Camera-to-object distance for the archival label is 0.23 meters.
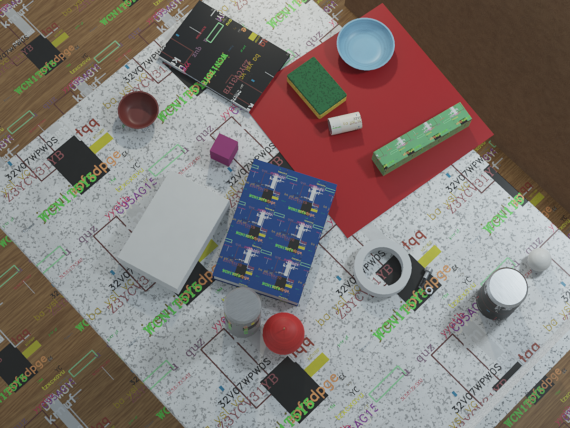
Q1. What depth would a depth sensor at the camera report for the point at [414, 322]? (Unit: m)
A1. Approximately 2.06 meters.

